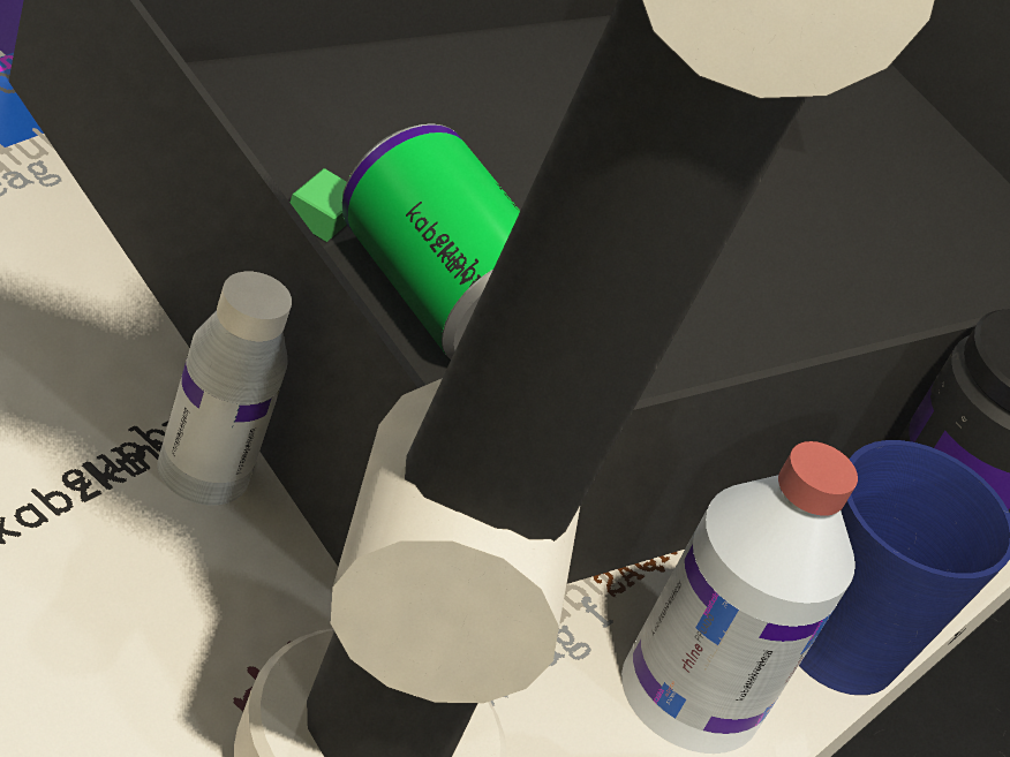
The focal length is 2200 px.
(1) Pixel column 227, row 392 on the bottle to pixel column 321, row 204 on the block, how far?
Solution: roughly 222 mm
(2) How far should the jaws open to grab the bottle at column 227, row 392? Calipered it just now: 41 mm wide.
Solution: It's 41 mm, as stated.
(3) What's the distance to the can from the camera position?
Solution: 1076 mm from the camera.
